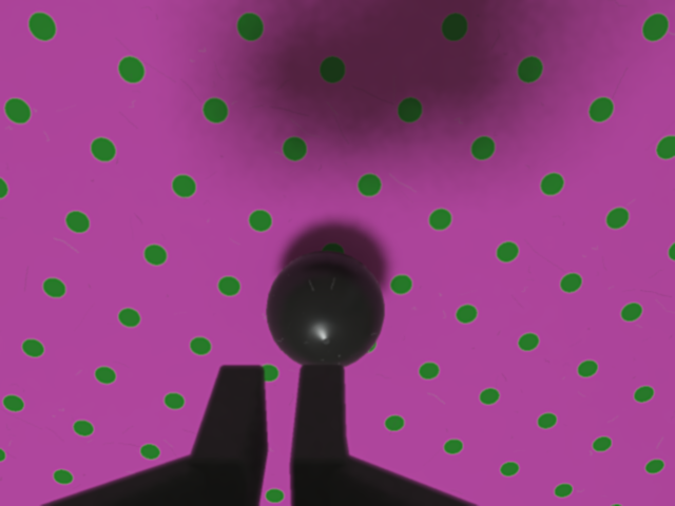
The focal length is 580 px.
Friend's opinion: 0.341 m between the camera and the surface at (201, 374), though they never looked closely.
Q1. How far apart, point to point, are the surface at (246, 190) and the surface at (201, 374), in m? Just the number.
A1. 0.084

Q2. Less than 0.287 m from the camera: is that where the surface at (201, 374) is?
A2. yep

